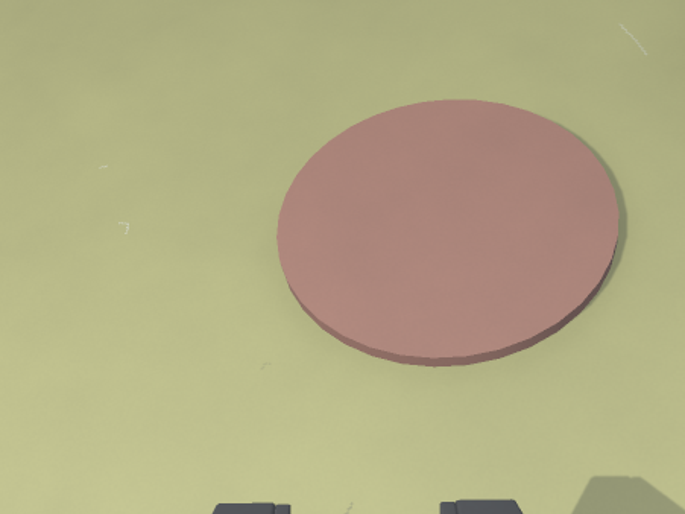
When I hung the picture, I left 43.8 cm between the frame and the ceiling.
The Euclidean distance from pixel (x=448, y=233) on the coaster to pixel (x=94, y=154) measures 12 cm.
